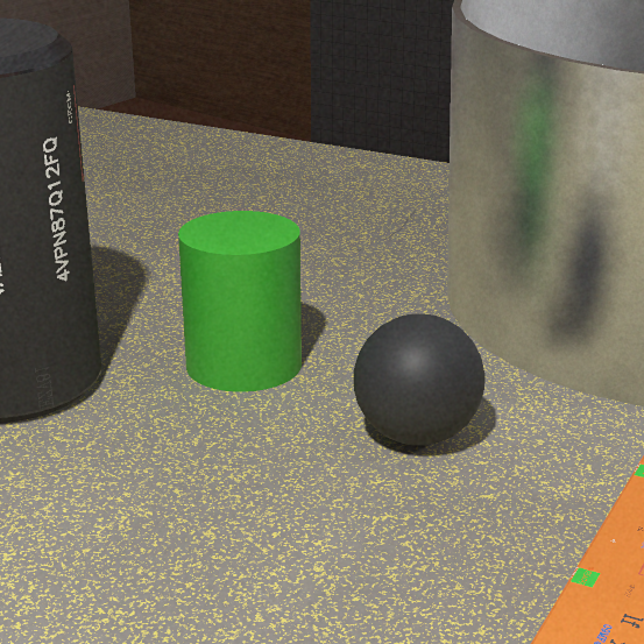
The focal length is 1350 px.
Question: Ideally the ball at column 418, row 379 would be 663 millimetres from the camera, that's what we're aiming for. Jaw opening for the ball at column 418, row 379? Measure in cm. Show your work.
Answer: Depth ~ 42.7 cm
Endpoints: (373, 425), (465, 333)
Size in the image = sqrt((465 - 373)**2 + (425 - 333)**2) = 130 px
True size = depth * size in the image / focal length = 42.7 * 130 / 1350 = 4.1 cm
